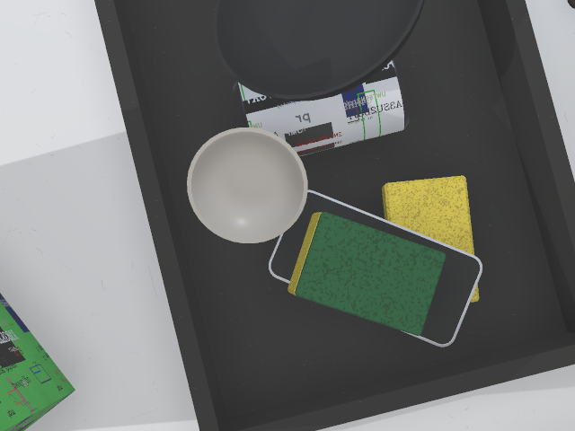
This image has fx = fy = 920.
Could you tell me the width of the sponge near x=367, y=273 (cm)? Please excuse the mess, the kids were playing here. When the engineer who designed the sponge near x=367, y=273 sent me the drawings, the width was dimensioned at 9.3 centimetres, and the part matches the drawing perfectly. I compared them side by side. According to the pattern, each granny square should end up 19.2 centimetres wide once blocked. 9.3 centimetres.
